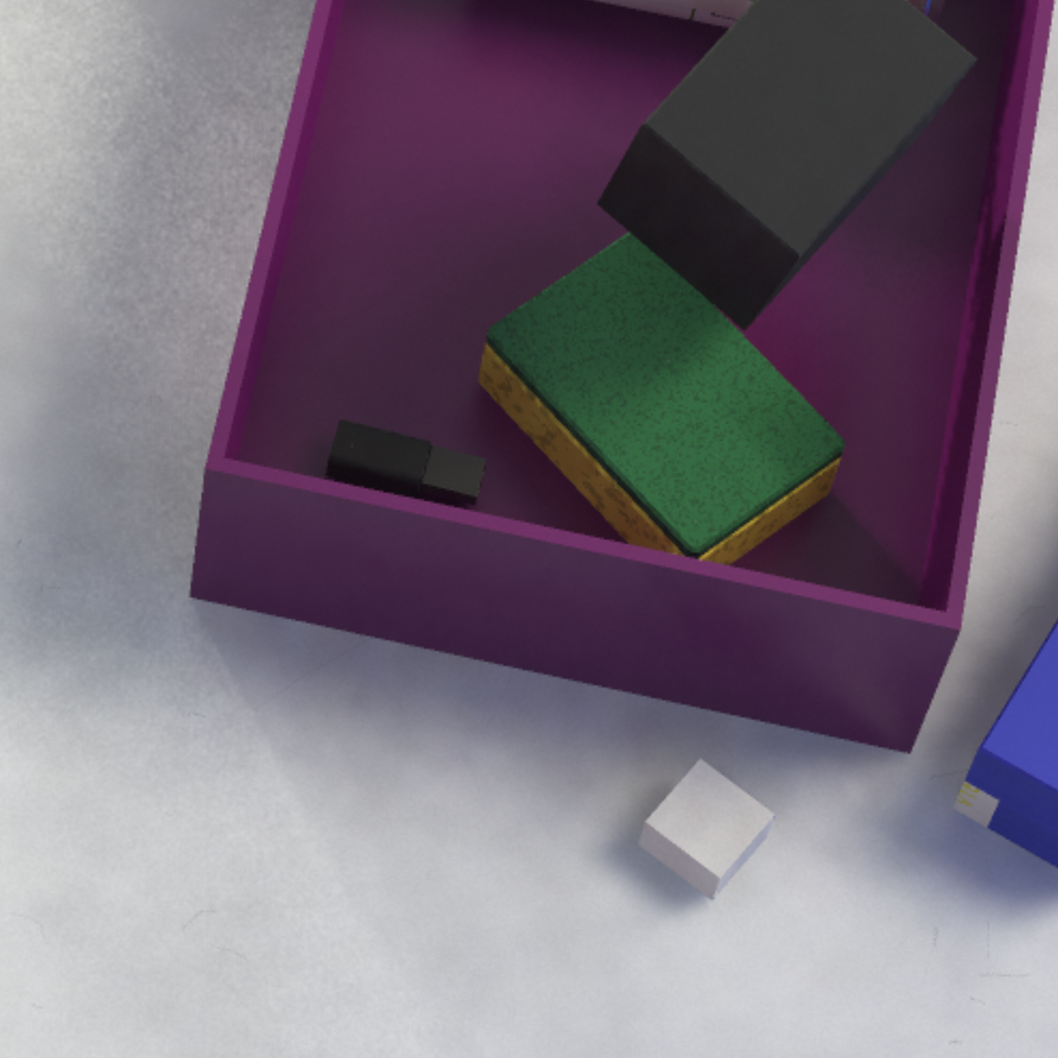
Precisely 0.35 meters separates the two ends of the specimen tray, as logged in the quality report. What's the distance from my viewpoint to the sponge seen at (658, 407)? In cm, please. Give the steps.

Real size ≈ 9.2 cm
Opposite edges: (547, 289), (773, 532)
Size in pixels = √((773 - 547)² + (532 - 289)²) = 332 px
Focal length ≈ 5170 px
Depth = focal length · real size / size in pixels = 5170 · 9.2 / 332 = 143.3 cm
